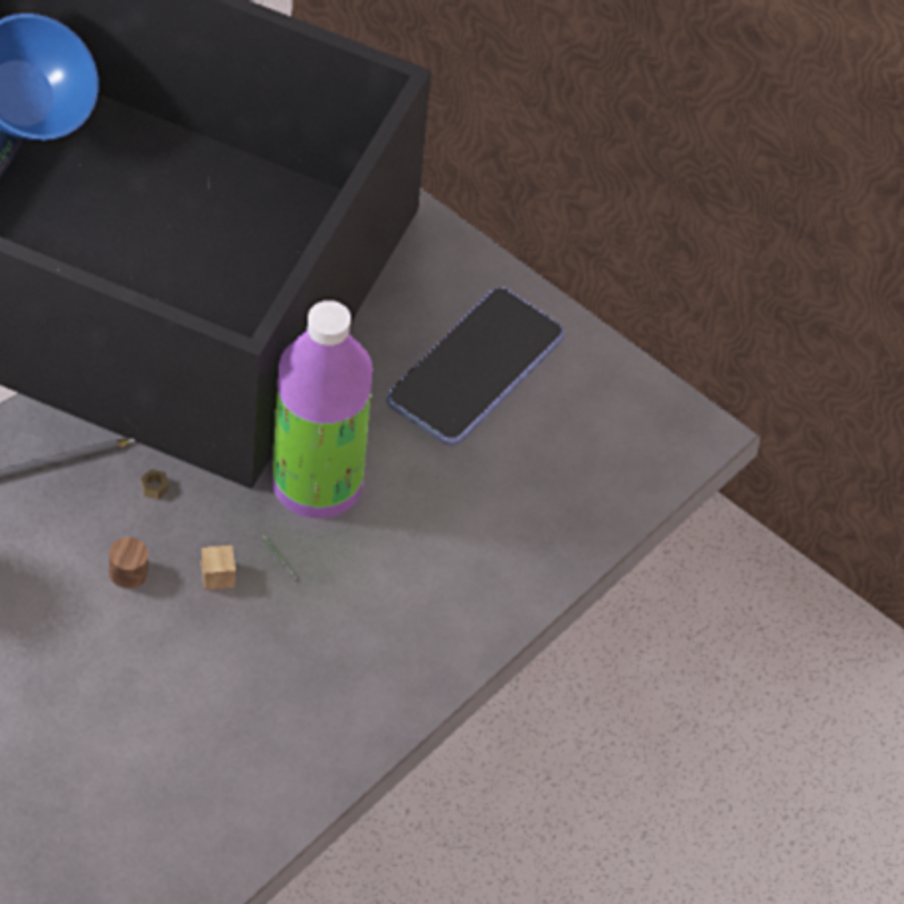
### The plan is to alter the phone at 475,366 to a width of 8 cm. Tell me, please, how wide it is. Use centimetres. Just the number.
7

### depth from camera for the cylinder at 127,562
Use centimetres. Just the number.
377

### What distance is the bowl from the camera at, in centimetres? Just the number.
395

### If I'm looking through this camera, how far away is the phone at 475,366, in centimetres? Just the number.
388

